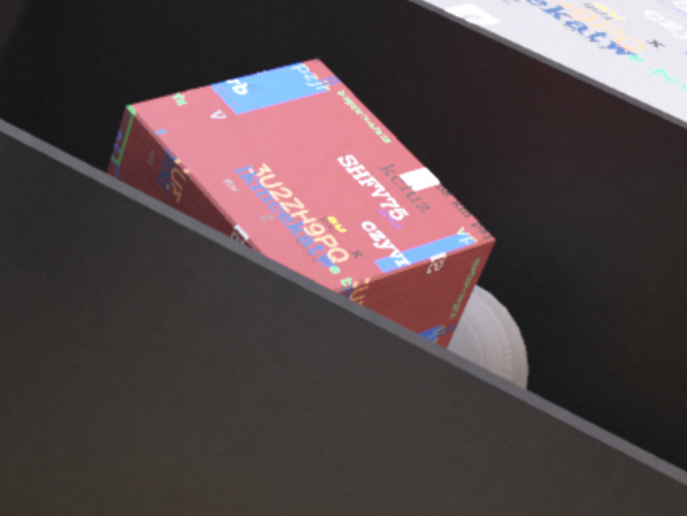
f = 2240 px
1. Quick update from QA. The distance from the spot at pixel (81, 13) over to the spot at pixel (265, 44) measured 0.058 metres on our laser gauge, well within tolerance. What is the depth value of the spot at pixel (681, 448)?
0.584 metres
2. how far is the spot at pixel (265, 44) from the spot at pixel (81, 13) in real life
0.058 metres
